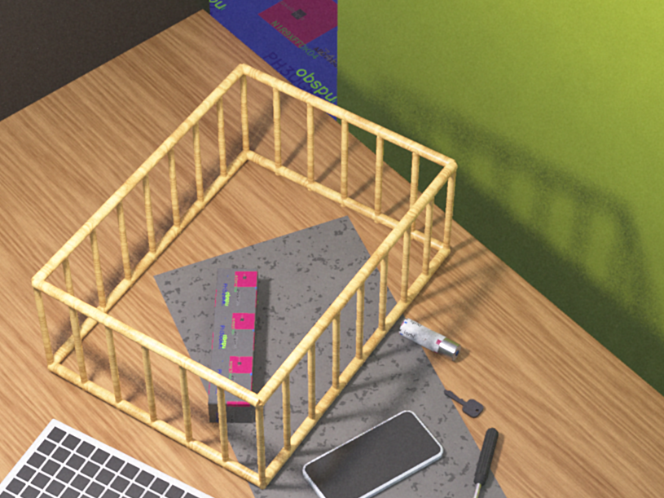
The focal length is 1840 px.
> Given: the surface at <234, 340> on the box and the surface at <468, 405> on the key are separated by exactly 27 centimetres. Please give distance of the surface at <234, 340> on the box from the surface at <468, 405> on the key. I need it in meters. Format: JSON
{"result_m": 0.27}
